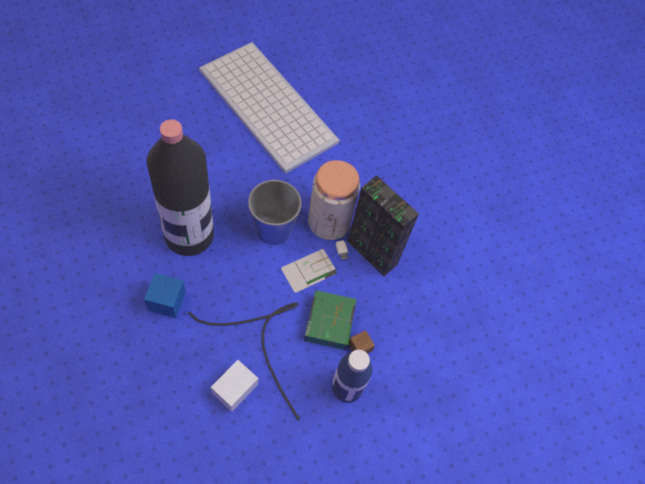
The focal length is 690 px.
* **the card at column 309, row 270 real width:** 5 cm.
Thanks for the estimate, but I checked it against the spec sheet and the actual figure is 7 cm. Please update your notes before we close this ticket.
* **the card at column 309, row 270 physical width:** 7 cm.
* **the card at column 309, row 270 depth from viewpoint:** 165 cm.
